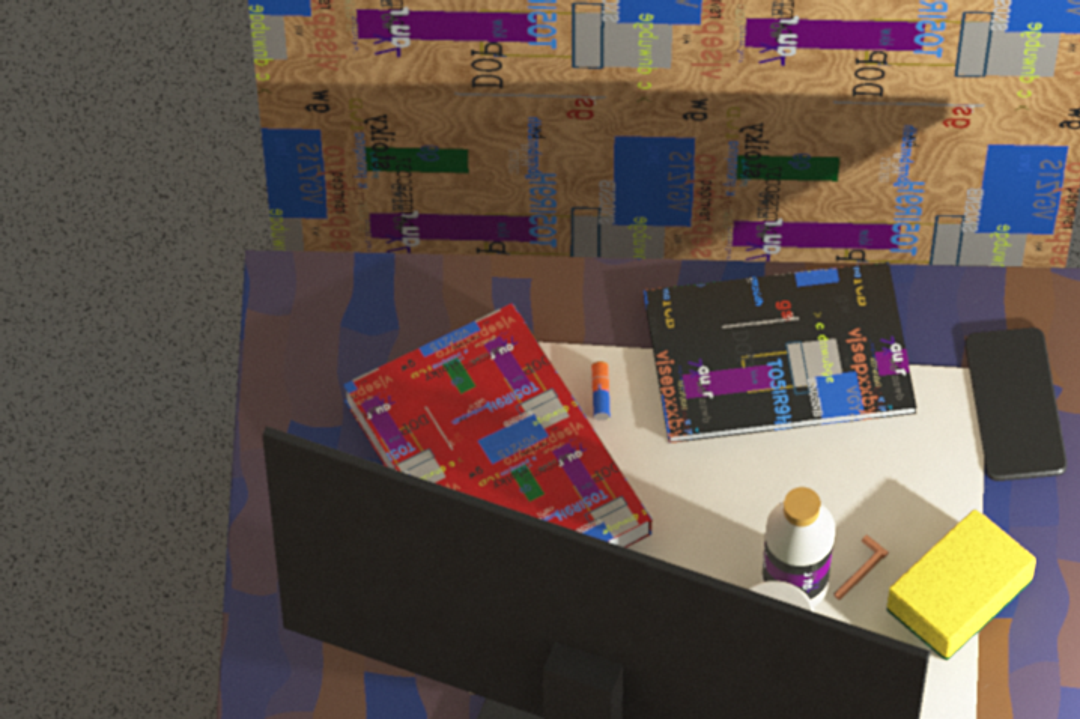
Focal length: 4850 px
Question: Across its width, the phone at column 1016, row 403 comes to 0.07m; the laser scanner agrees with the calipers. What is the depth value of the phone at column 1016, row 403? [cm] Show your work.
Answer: Real span ≈ 7.0 cm (from the question)
Edge pixels: (977, 410), (1054, 397)
Span in the image = √((1054 − 977)² + (410 − 397)²) = 78 px
Depth = focal length × real span / span in the image = 4850 × 7.0 / 78 = 435.3 cm
